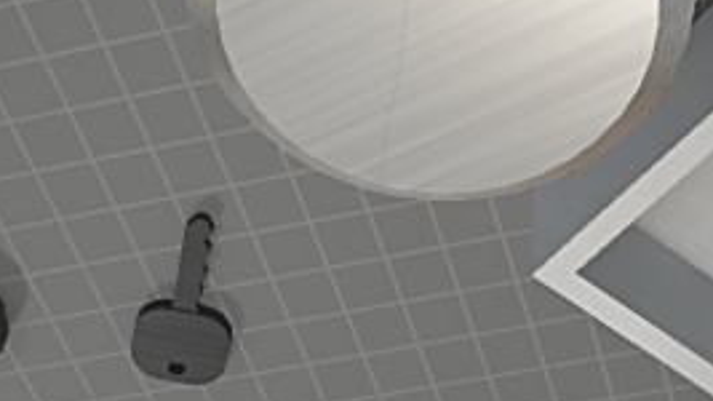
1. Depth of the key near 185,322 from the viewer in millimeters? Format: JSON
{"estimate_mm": 377}
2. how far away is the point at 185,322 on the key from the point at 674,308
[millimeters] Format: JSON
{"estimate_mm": 108}
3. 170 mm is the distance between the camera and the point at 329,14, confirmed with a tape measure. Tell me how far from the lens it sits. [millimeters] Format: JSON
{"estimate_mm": 170}
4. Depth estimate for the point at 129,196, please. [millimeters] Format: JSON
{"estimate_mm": 355}
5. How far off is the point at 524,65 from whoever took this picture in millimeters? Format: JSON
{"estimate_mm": 171}
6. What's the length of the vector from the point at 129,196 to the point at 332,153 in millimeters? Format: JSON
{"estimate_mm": 180}
